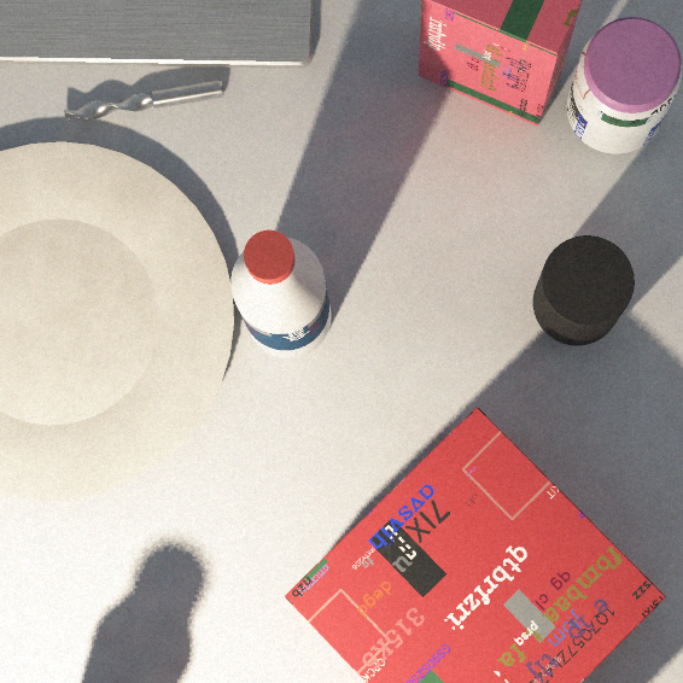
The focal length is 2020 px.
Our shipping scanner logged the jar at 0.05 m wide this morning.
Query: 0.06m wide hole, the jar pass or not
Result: Yes.
